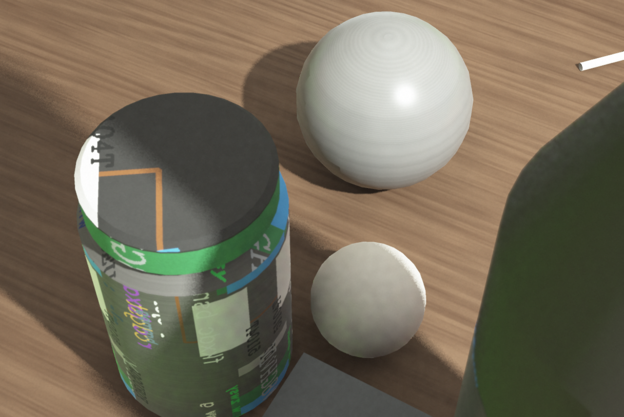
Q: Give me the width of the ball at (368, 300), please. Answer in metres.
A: 0.039 metres
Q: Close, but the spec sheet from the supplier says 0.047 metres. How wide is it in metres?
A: 0.047 metres
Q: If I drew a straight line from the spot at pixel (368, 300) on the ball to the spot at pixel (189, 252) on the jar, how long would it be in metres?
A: 0.106 metres
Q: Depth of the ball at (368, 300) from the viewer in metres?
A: 0.435 metres
